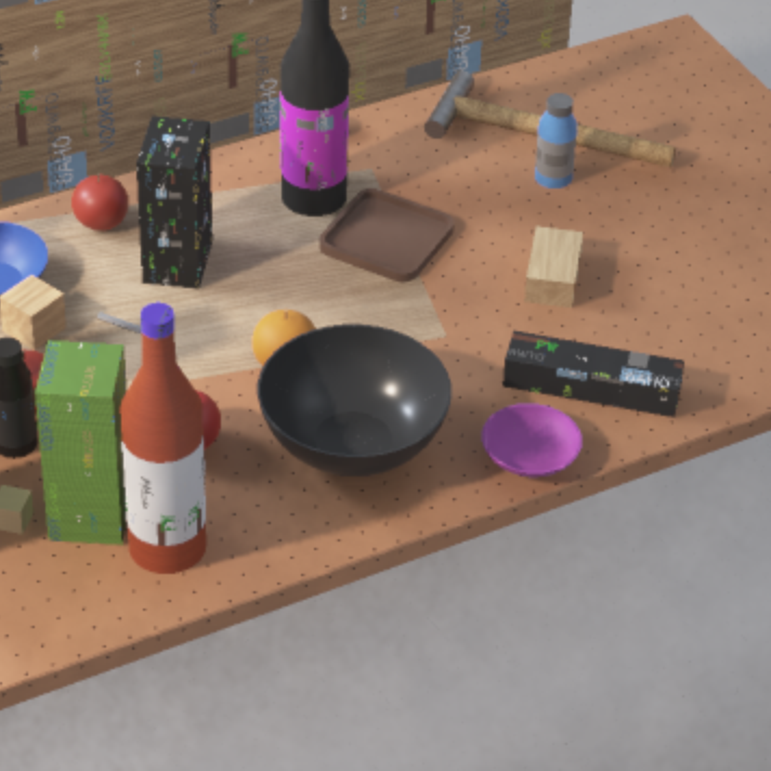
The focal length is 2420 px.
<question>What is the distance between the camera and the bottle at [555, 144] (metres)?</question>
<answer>2.78 meters</answer>
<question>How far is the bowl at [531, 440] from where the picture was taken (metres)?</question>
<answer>2.49 meters</answer>
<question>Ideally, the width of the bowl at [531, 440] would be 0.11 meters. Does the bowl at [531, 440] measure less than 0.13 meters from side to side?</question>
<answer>Yes</answer>
